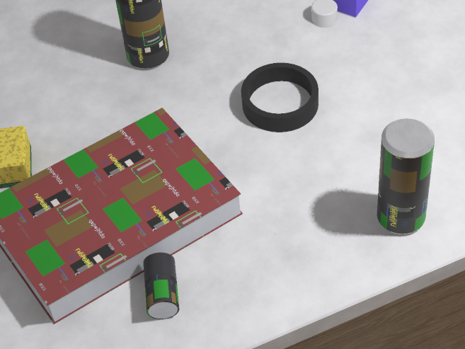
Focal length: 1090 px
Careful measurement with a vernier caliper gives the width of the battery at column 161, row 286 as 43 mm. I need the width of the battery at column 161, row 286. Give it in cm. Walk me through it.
Real size: about 4.3 cm (your figure)
Answer: 4.3 cm
